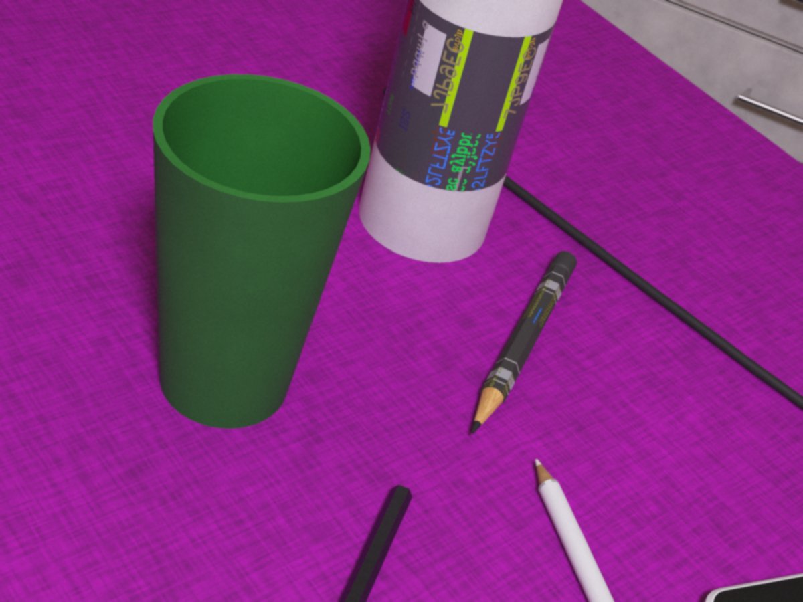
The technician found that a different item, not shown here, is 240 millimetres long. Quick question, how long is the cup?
125 millimetres
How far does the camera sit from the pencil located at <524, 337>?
497 millimetres
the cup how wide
60 millimetres
